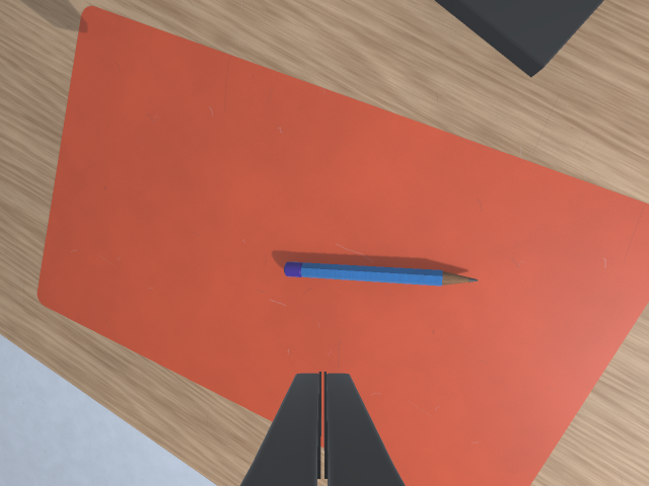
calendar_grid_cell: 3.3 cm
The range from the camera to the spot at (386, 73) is 21.2 cm.
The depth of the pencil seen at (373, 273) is 22.6 cm.
